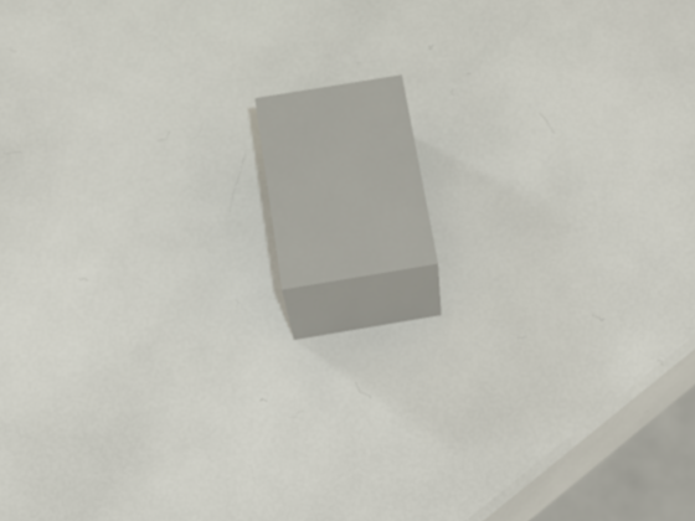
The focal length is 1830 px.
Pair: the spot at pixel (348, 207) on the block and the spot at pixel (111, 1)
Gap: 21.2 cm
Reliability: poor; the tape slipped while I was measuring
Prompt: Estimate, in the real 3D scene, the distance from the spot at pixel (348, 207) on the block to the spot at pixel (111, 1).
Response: 10.4 cm

